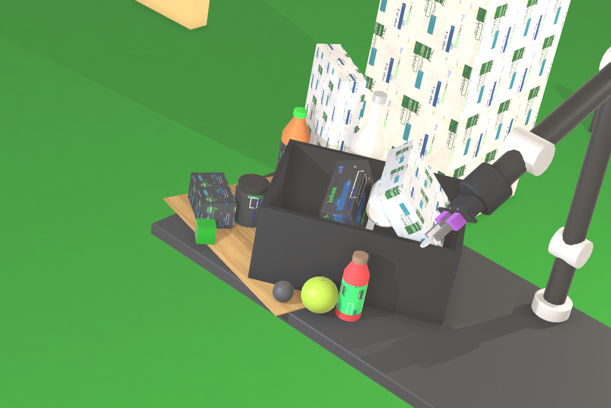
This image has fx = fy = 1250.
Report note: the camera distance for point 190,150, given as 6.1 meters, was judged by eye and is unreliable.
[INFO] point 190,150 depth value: 4.66 meters.
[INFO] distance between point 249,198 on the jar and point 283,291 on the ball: 0.28 meters.
